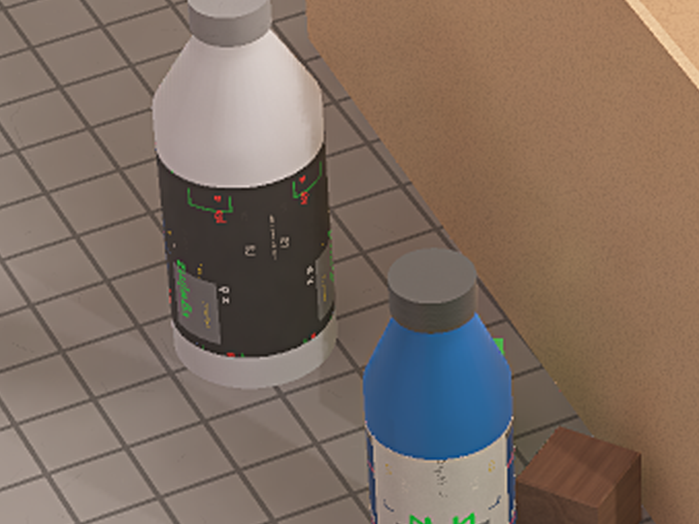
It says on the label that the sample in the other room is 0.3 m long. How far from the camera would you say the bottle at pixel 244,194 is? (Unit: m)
1.7 m
